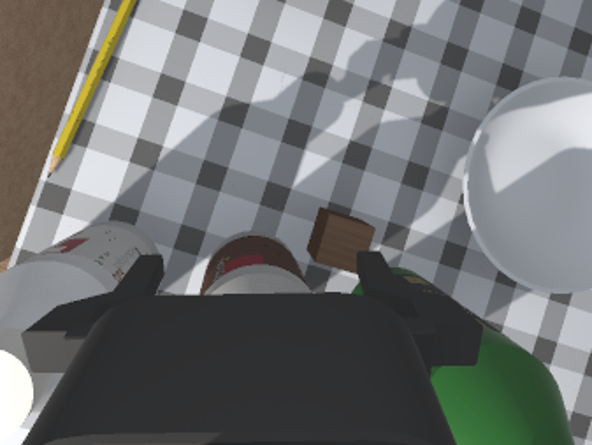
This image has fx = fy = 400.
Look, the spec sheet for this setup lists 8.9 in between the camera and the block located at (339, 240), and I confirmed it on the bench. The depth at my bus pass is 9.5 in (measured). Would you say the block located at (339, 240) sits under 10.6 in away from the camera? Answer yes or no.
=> yes
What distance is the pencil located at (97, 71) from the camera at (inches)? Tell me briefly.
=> The camera is separated from the pencil located at (97, 71) by 8.2 in.
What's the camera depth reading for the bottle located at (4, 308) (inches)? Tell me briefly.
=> In camera coordinates, the bottle located at (4, 308) has a depth of 5.5 in.
